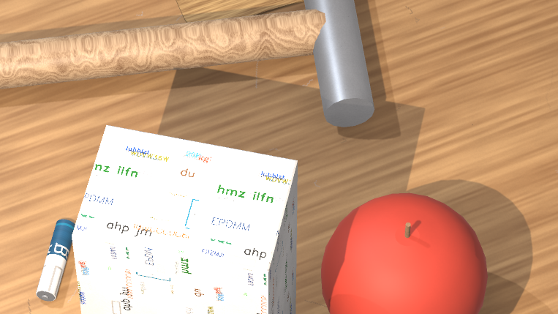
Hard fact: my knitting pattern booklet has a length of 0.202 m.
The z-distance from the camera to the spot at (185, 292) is 1.19 m.
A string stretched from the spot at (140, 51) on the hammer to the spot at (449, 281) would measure 0.233 m.
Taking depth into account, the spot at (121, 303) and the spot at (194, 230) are 0.065 m apart.
